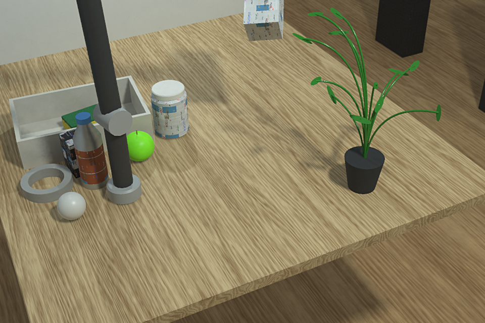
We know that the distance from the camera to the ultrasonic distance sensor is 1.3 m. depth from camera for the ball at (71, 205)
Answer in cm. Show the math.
Real size: about 5.4 cm
Edges: (57, 205), (85, 205)
Apparent size = 85 - 57 = 28 px
Focal length: about 650 px
Distance from the camera = focal length * real size / apparent size = 650 * 5.4 / 28 = 125.4 cm
